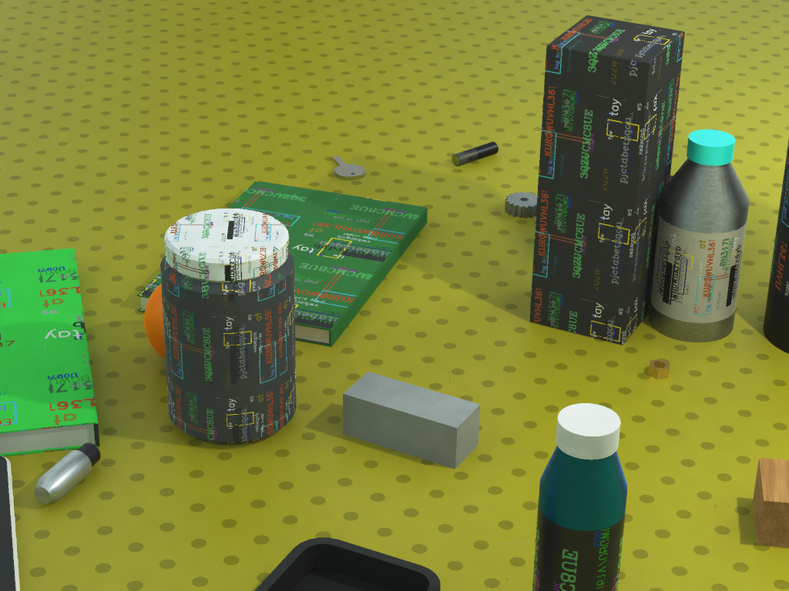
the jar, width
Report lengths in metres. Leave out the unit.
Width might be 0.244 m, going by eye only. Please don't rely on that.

0.076

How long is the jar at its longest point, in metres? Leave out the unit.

0.14

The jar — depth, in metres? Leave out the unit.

0.951

